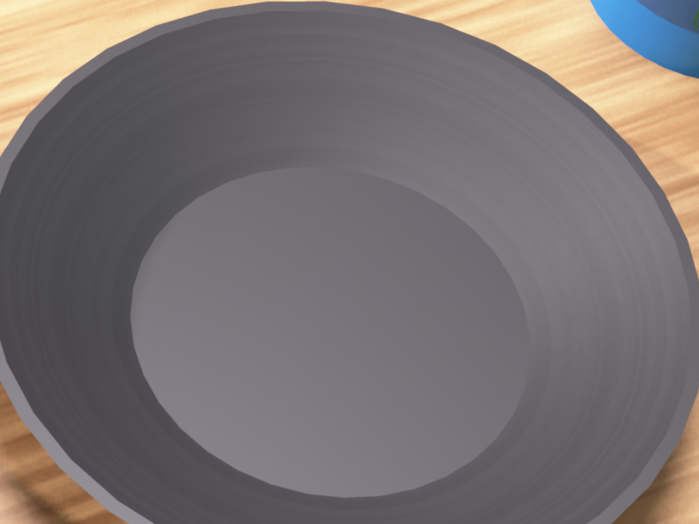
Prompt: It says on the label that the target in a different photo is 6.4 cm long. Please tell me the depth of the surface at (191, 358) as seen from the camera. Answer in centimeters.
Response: approx. 55 centimeters

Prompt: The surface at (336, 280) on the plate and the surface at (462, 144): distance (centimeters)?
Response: approx. 4.7 centimeters

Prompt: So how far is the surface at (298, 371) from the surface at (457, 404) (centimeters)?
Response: approx. 3.5 centimeters

